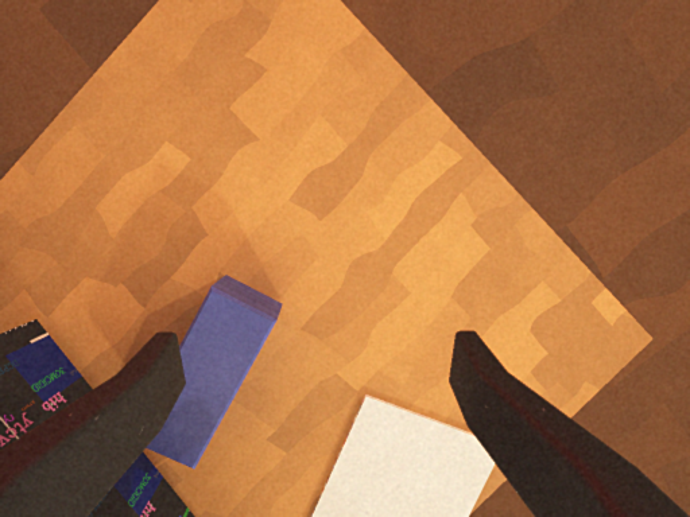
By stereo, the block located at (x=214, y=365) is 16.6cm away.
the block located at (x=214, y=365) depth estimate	16.6cm
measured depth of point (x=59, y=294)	18.6cm
